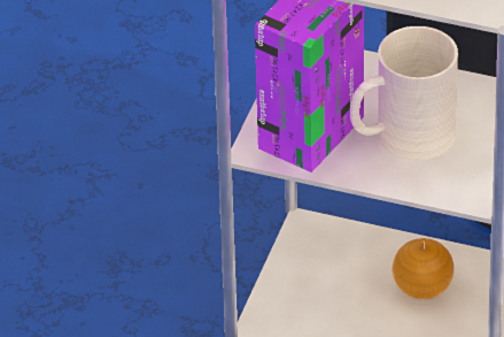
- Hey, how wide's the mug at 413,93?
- 0.1 m
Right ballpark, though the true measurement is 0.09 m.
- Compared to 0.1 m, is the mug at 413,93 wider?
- No
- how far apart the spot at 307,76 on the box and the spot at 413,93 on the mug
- 0.1 m
